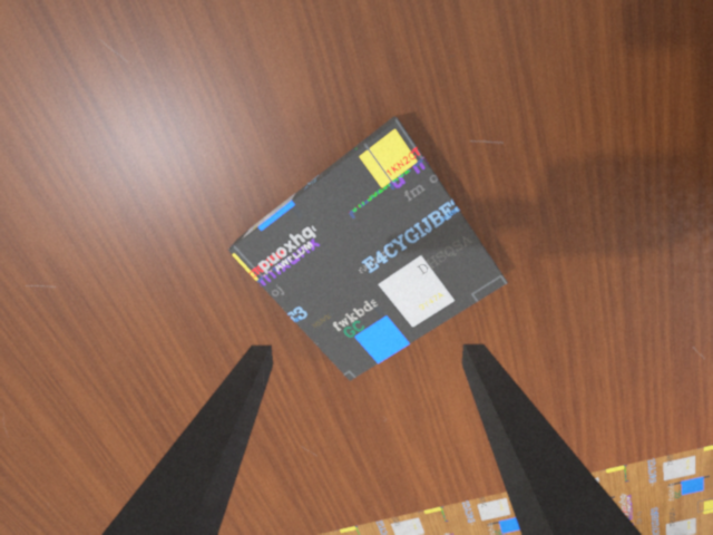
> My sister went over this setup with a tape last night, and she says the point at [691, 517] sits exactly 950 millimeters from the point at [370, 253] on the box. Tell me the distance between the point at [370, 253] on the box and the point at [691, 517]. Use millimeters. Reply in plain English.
The vector from the point at [370, 253] on the box to the point at [691, 517] has a length of 950 millimeters.
